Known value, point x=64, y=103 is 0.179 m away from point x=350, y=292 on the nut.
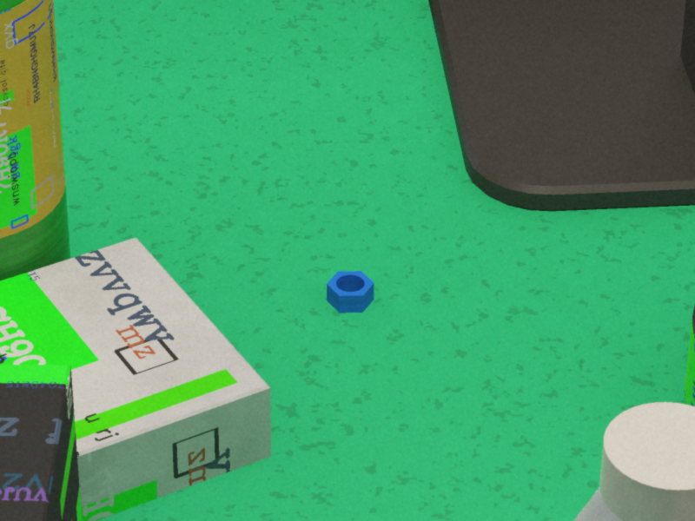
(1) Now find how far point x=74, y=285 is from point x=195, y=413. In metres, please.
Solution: approximately 0.082 m
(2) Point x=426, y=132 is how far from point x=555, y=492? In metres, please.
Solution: approximately 0.22 m
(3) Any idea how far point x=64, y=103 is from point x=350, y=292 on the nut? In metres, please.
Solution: 0.179 m
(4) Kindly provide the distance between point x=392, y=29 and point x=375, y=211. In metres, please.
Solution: approximately 0.135 m
